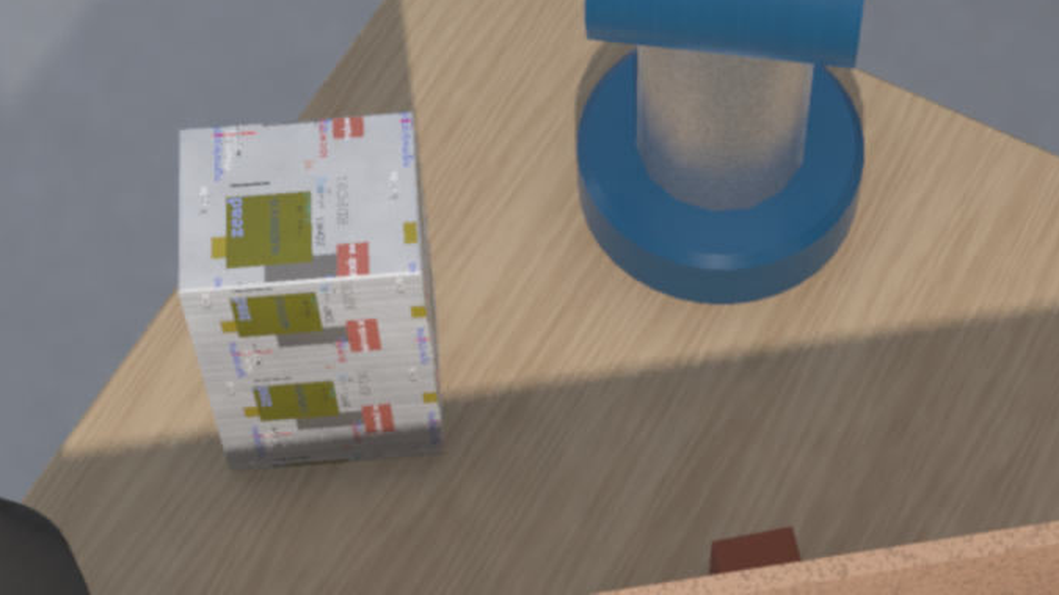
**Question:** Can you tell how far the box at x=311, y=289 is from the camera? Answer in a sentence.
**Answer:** The camera is 824 millimetres from the box at x=311, y=289.

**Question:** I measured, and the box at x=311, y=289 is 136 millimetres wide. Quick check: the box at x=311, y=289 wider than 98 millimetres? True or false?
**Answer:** True

